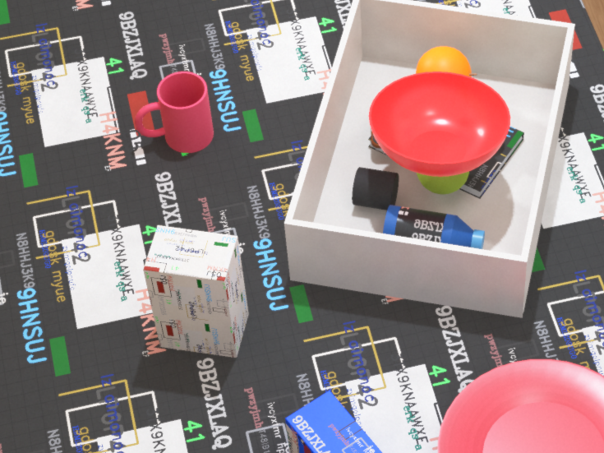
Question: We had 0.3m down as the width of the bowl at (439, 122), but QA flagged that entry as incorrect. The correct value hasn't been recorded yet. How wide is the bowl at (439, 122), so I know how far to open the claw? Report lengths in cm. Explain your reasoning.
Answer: Distance ~ 223.8 cm
Opposite edges: (370, 124), (509, 124)
Span in the image = 509 - 370 = 139 px
Focal length ~ 1760 px
Actual span = distance * span in the image / focal length = 223.8 * 139 / 1760 = 17.7 cm
